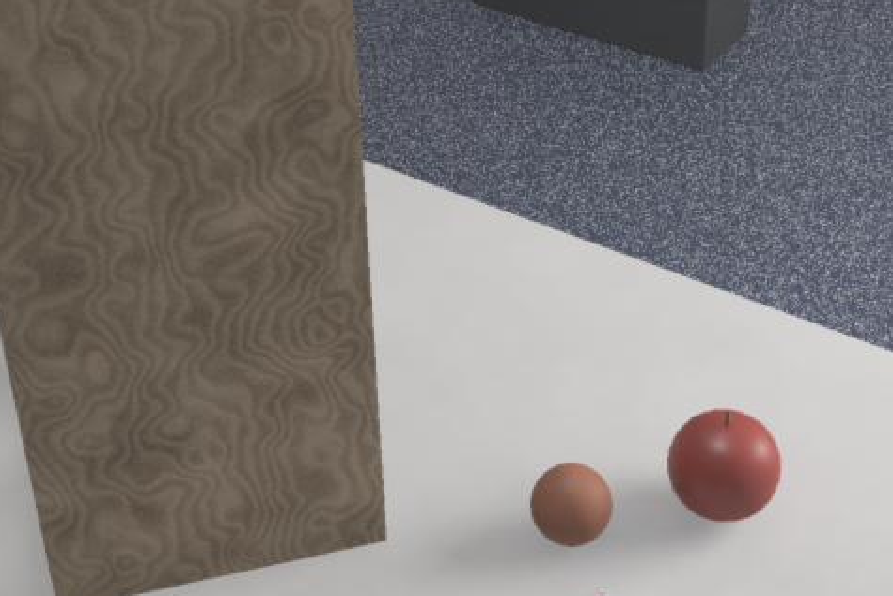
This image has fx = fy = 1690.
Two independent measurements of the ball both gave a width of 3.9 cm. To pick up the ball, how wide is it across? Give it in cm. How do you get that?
Actual size ≈ 3.9 cm (as stated)
Answer: 3.9 cm
